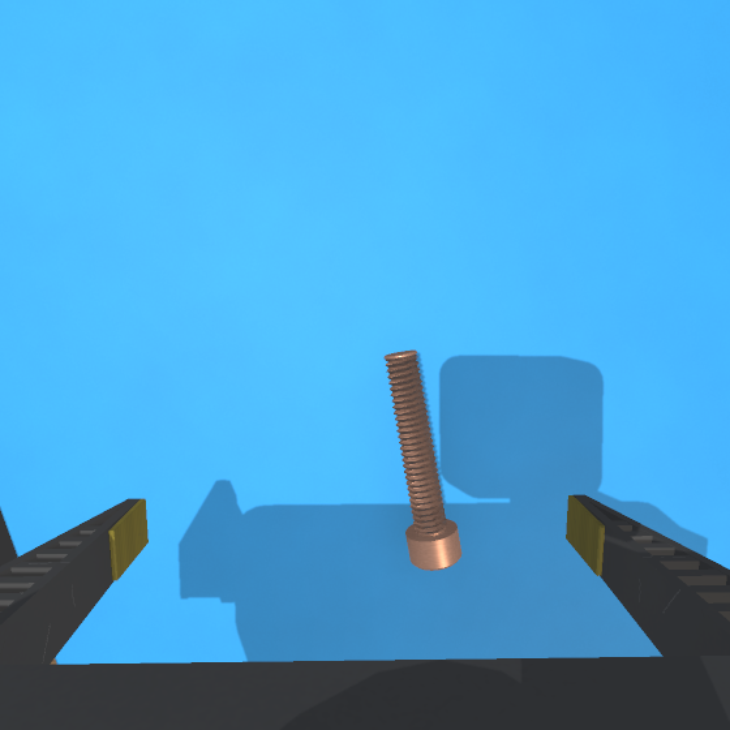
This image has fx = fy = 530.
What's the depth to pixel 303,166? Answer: 0.184 meters
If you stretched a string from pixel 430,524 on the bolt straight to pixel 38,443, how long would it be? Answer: 0.143 meters
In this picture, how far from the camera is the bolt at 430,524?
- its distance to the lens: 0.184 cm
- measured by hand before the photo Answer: I think there's been a mix-up: it looks like 0.184 meters, not 0.184 cm.
